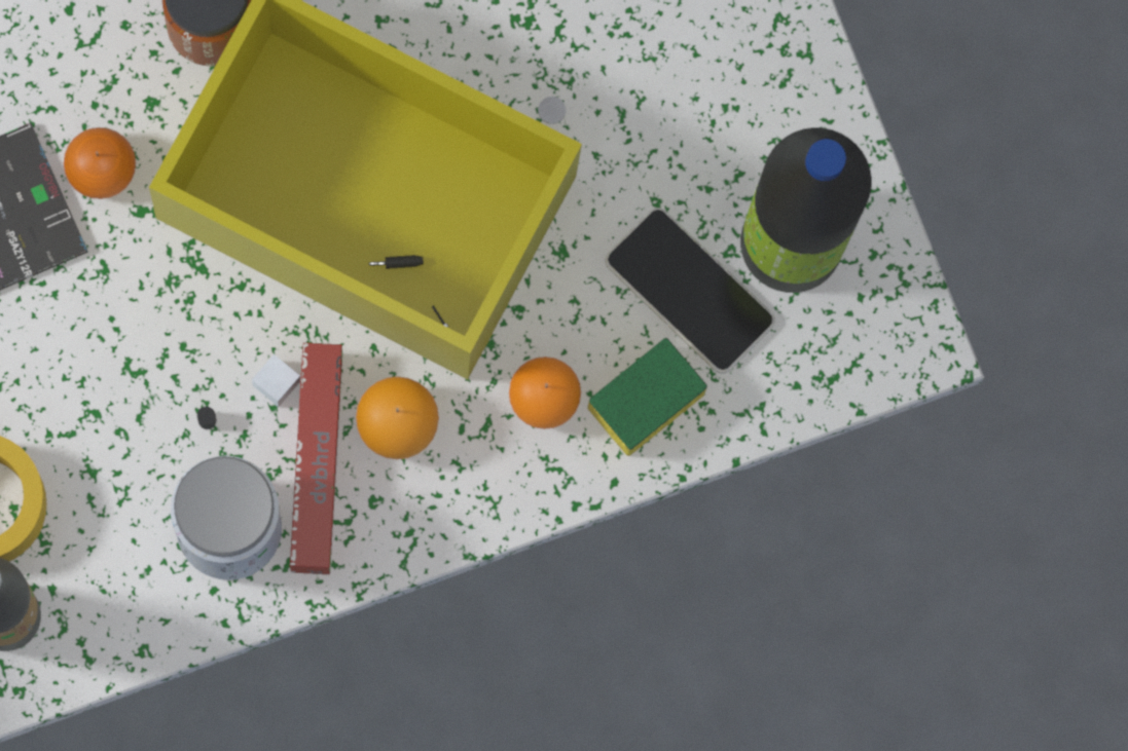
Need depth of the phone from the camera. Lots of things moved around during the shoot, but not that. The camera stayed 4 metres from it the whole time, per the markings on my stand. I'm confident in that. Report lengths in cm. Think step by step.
Depth ≈ 400.0 cm, as given
So the depth is 400.0 cm.
